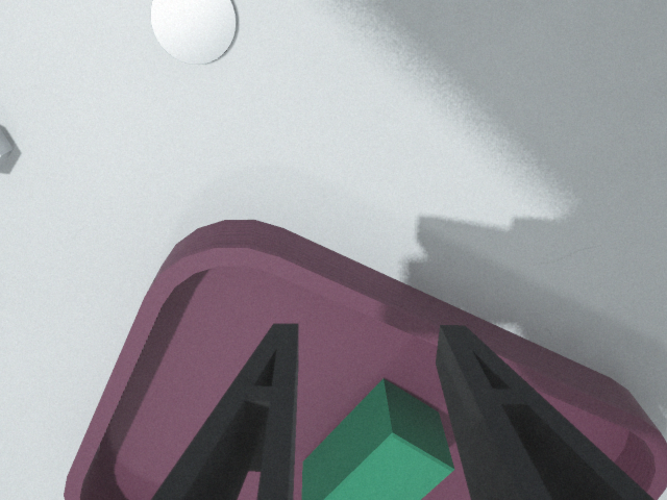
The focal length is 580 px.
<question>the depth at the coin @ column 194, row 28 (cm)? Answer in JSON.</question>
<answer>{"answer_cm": 17.1}</answer>
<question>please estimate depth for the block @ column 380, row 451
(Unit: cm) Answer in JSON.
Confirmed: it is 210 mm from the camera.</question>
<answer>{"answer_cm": 21}</answer>
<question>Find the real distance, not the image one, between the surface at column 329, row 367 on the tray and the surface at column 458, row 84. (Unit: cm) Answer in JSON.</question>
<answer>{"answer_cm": 11.8}</answer>
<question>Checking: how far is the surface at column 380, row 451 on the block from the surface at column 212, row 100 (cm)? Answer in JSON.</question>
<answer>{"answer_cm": 13.7}</answer>
